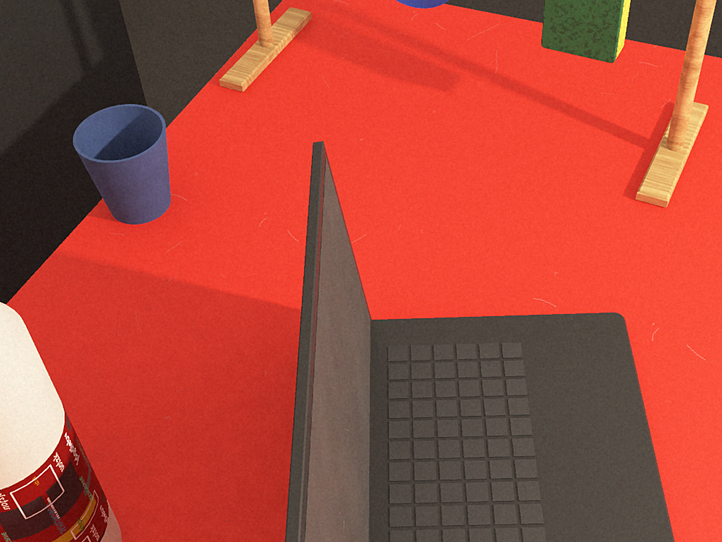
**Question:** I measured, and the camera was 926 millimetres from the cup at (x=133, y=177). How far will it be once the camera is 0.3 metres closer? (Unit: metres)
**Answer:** It works out to 0.626 metres.

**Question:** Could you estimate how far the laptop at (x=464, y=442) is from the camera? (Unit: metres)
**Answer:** 0.77 metres from the camera.

